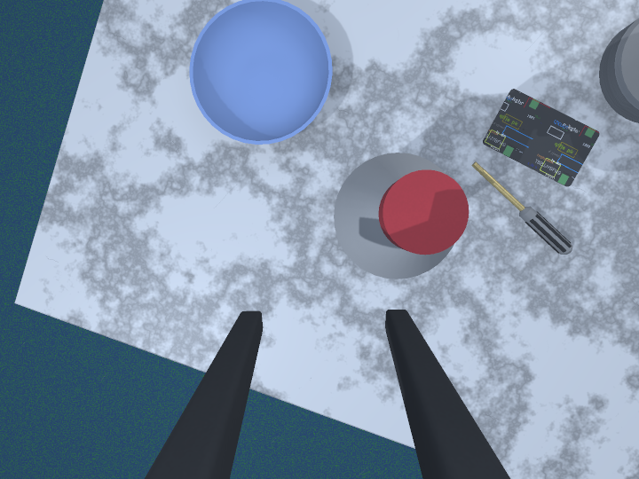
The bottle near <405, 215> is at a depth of 4.9 inches.
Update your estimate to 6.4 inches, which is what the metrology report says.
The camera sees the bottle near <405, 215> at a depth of 6.4 inches.
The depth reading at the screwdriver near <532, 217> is 15.5 inches.
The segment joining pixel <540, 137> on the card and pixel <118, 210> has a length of 20.2 inches.
